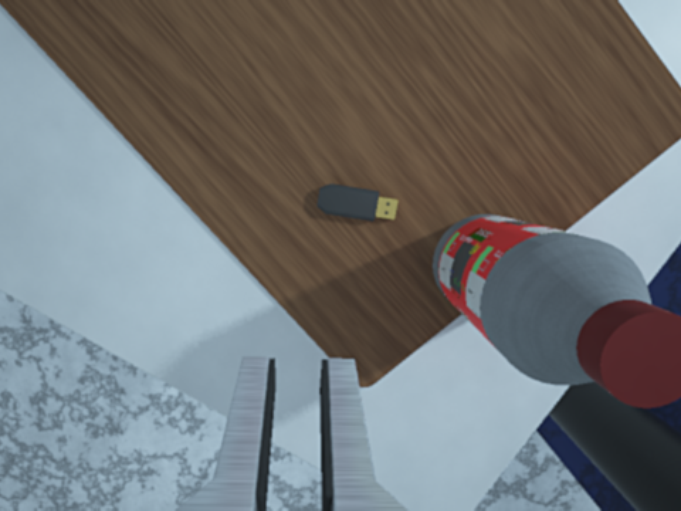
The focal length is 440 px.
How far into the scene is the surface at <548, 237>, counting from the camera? The surface at <548, 237> sits about 7.1 inches away.
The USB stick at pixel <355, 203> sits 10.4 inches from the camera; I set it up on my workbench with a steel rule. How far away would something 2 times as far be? That would be 20.8 inches.
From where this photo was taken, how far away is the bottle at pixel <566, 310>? 6.1 inches.
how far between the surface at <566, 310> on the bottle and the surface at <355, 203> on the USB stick 5.4 inches
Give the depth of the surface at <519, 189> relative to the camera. 10.7 inches.
